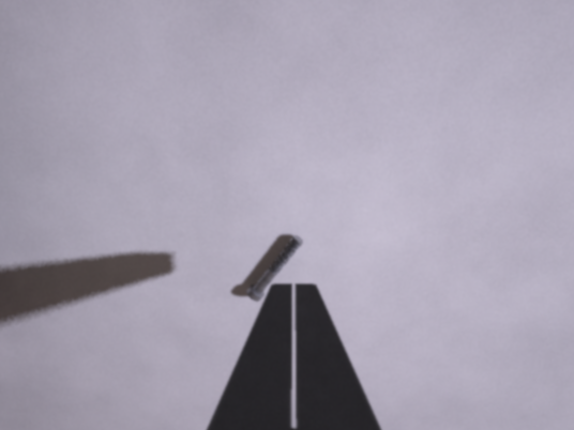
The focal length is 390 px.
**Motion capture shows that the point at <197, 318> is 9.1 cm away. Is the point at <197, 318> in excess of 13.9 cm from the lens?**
no

